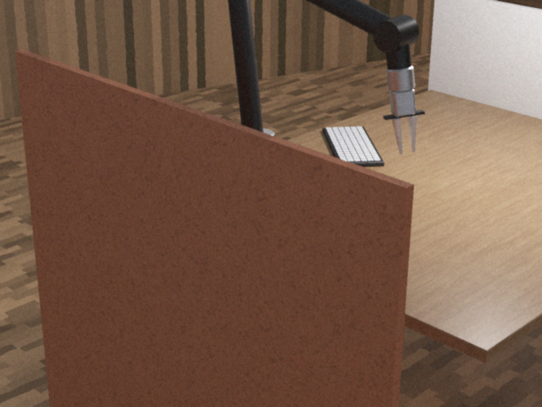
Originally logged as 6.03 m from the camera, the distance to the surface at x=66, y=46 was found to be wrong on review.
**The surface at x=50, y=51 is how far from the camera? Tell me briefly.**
Depth: 5.15 m.

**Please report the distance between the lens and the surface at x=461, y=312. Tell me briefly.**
2.09 m, roughly.

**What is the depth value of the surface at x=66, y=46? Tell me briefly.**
Somewhere near 5.18 m.

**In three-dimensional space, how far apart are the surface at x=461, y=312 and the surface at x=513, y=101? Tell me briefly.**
I get 1.37 m.

